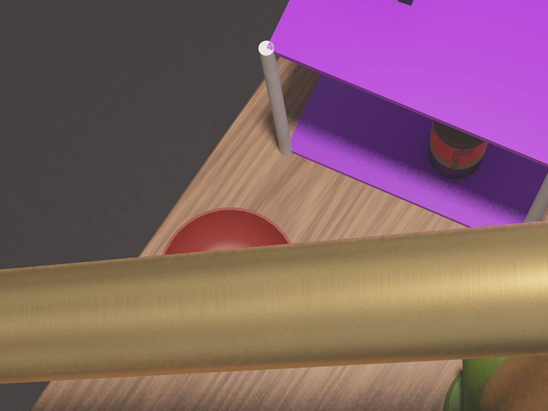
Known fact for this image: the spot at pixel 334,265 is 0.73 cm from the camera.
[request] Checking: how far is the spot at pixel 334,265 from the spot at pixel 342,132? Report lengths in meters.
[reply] 0.775m.
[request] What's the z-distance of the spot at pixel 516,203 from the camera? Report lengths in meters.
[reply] 1.467m.
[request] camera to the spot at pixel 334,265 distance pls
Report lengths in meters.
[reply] Roughly 0.733m. The 0.73 cm figure must have the wrong number or unit.
